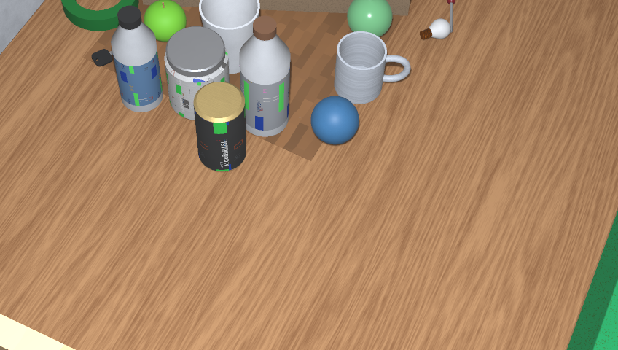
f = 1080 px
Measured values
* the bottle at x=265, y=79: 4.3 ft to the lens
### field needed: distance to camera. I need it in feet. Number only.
4.3

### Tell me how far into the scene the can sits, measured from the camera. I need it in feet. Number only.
4.2

